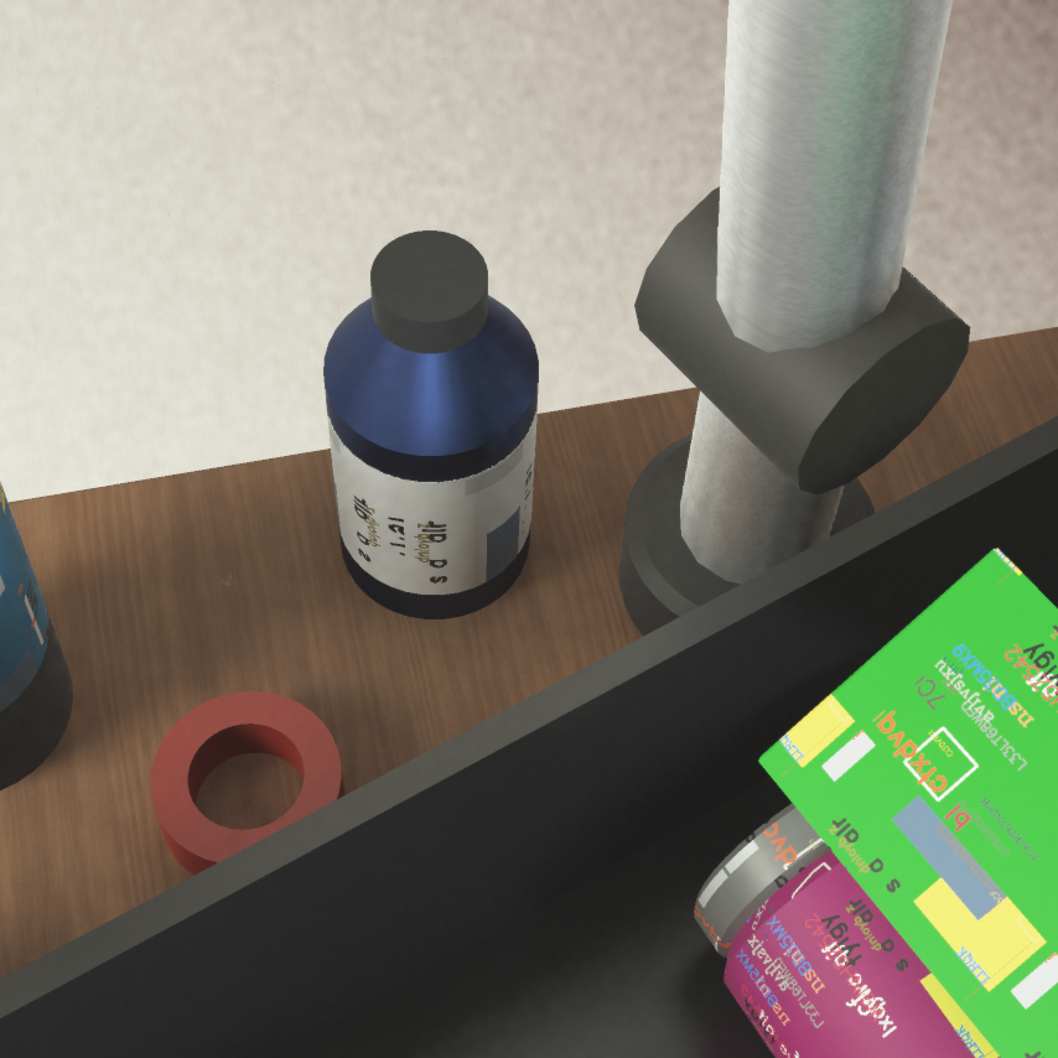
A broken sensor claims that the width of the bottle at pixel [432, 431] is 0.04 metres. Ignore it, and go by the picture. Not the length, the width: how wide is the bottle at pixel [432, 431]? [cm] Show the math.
Distance: about 52.8 cm
Endpoints: (328, 424), (535, 424)
Size in pixels = 535 - 328 = 207 px
Focal length: about 1960 px
Actual size = distance * size in pixels / focal length = 52.8 * 207 / 1960 = 5.6 cm
